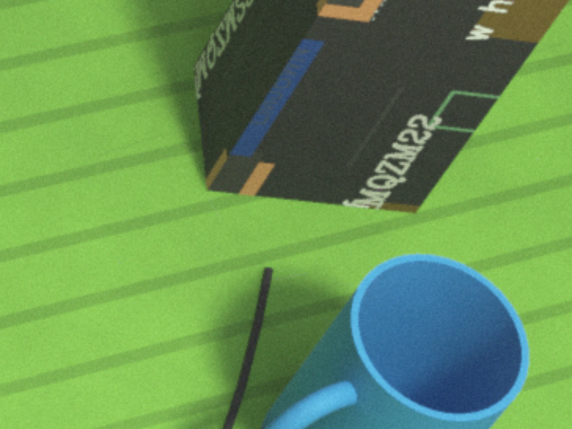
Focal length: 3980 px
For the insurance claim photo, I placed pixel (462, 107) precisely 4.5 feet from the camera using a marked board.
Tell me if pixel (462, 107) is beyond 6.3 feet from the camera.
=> Nope.
